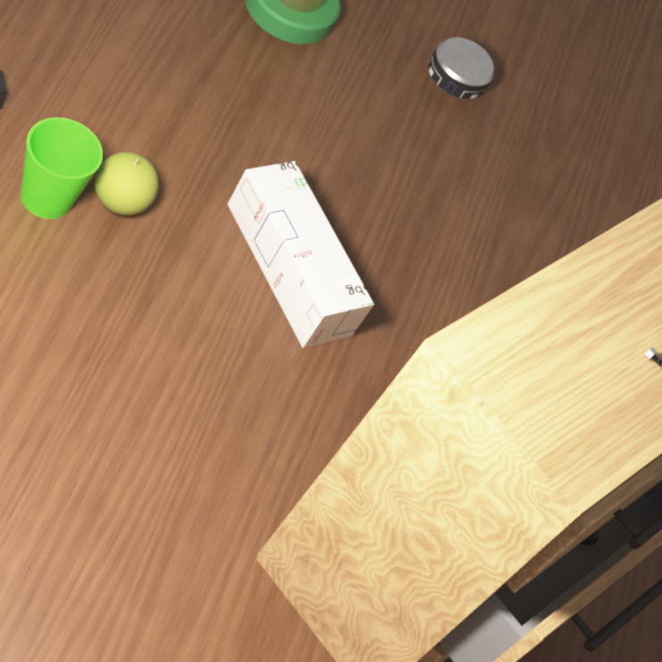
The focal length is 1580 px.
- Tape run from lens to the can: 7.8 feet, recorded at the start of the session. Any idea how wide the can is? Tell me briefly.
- The can measures 0.3 feet across.
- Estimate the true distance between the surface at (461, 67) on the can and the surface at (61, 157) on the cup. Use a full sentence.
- In the real scene, the surface at (461, 67) on the can and the surface at (61, 157) on the cup are separated by 2.3 feet, point to point.
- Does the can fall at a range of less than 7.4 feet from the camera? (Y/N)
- N
